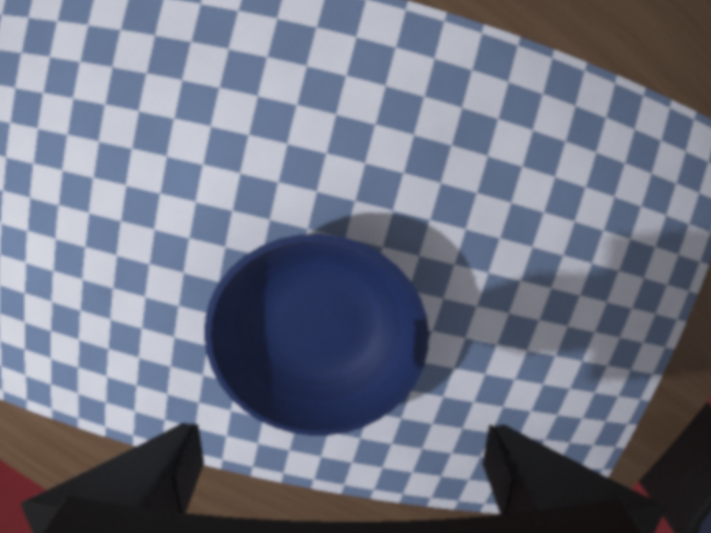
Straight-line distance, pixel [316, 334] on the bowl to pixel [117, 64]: 0.15 meters.
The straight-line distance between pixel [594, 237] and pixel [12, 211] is 0.28 meters.
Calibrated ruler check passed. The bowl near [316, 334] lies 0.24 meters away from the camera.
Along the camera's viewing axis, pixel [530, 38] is 0.21 meters out.
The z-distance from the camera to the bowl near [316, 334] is 0.24 meters.
